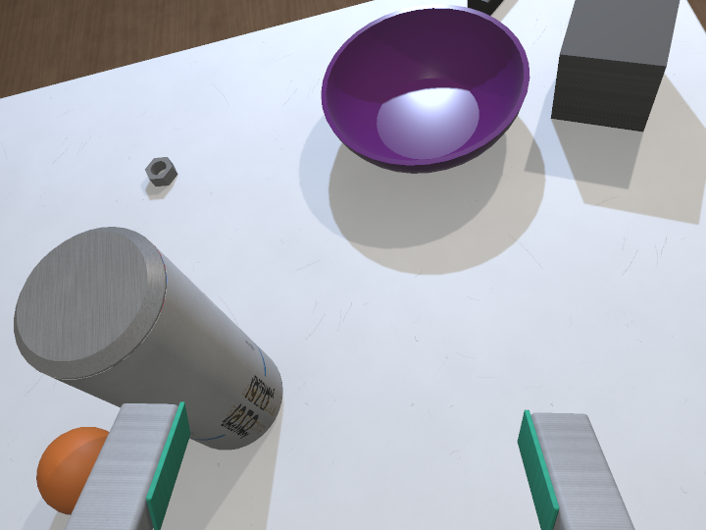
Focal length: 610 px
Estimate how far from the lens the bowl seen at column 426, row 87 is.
About 371 mm.
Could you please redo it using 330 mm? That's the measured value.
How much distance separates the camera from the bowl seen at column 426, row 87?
330 mm.
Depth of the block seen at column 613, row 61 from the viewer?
About 264 mm.
